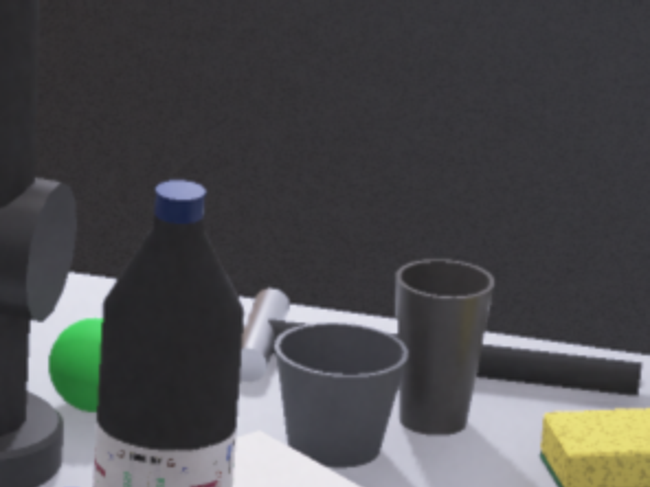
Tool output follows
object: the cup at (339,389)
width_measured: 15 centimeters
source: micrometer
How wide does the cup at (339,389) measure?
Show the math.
True size = 15.0 cm (as stated)
Answer: 15.0 cm
